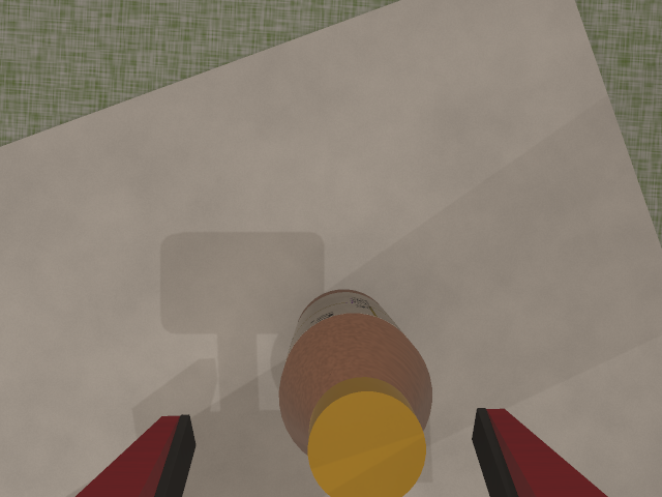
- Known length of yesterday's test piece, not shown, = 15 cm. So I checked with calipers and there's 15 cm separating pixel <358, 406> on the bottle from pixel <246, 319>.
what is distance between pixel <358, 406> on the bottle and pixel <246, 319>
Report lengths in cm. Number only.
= 15
